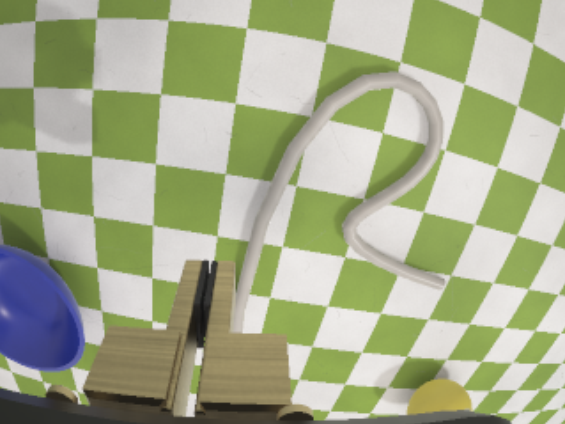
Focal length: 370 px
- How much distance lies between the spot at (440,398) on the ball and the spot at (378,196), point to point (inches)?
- around 5 inches
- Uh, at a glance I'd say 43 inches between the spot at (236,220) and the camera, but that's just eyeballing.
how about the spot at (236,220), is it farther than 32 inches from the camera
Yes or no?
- no
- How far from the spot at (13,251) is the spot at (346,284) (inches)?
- around 6 inches
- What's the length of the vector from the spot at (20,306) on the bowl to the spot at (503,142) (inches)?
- around 11 inches
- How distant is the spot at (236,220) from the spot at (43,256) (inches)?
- around 4 inches
